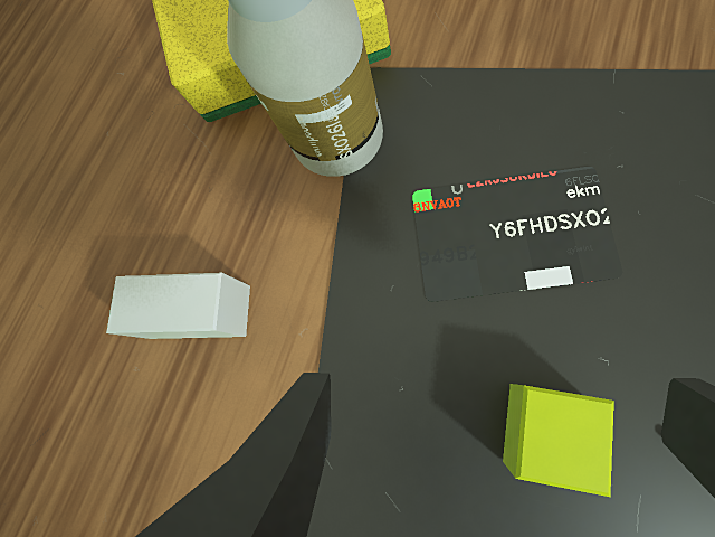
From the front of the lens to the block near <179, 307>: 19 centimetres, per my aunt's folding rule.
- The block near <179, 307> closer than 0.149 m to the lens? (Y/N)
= N.
